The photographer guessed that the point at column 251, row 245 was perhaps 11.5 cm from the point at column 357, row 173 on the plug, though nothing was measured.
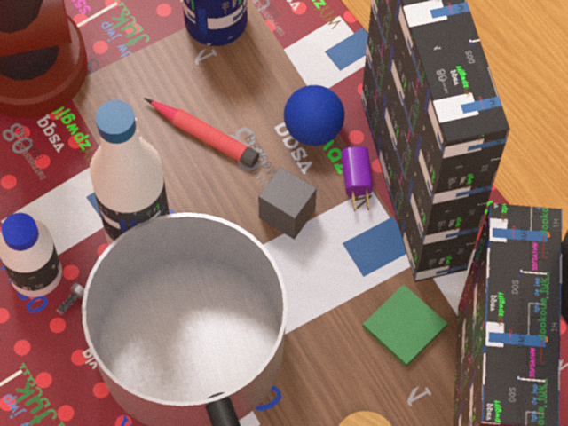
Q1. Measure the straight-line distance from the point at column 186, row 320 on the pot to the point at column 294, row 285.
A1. 10.2 cm

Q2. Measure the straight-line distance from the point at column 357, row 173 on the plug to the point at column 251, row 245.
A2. 14.7 cm

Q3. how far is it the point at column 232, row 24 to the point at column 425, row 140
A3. 31.9 cm

